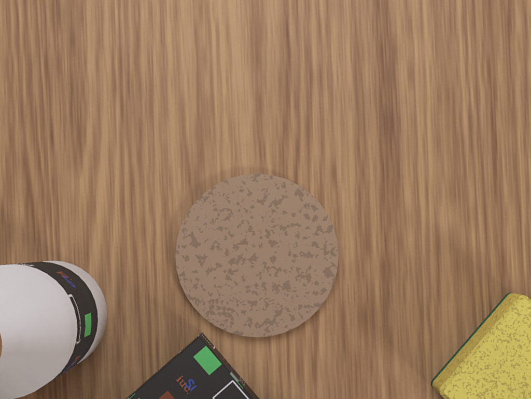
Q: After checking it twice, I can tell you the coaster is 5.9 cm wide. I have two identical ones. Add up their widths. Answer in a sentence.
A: That would be 11.8 cm.
